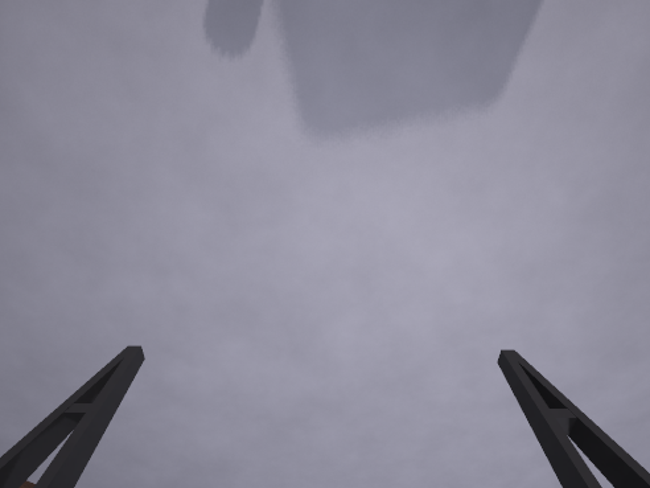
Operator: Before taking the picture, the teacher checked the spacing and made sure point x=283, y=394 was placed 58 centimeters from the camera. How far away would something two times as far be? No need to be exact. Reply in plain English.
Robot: That comes to 116 centimeters.
